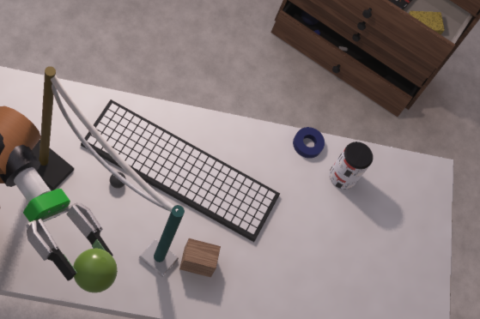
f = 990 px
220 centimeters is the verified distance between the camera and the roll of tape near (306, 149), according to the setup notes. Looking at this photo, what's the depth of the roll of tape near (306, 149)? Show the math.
Distance = 220.0 cm, as given
So the depth is 220.0 cm.
